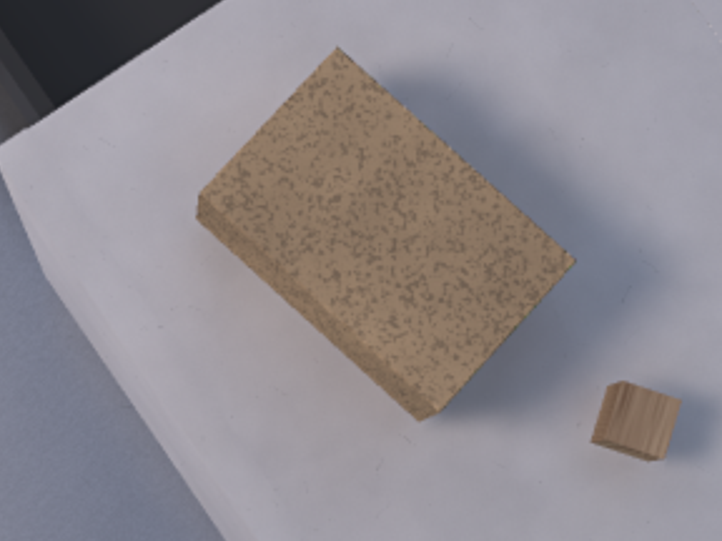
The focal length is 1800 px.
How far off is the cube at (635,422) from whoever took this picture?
73.1 centimeters
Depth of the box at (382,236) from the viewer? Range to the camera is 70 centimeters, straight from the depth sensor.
70 centimeters
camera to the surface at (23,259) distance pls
110.3 centimeters
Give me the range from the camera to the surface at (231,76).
76.4 centimeters
